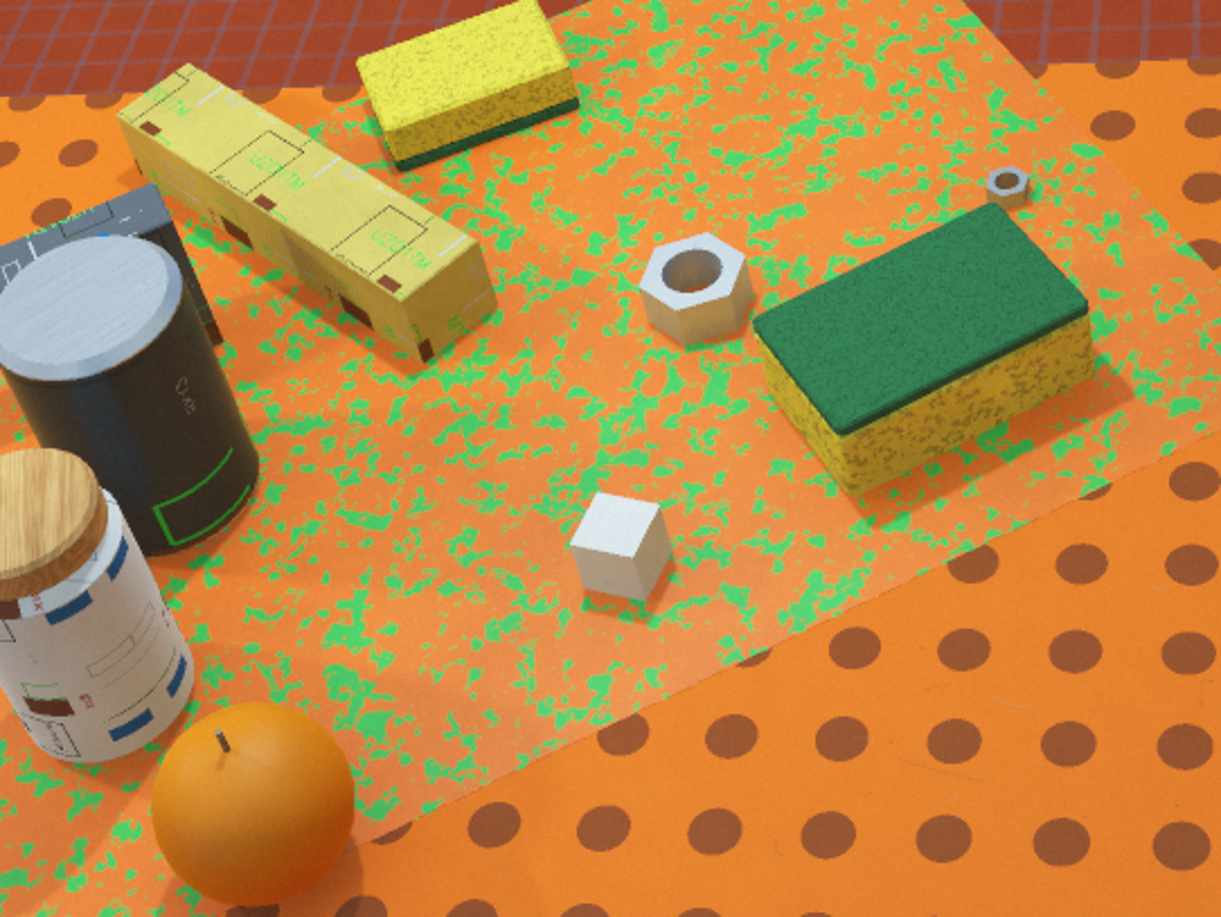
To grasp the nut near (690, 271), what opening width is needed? Approximately 4 cm.
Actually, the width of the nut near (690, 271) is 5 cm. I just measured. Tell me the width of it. 5 cm.
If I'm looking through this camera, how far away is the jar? Approximately 108 cm.
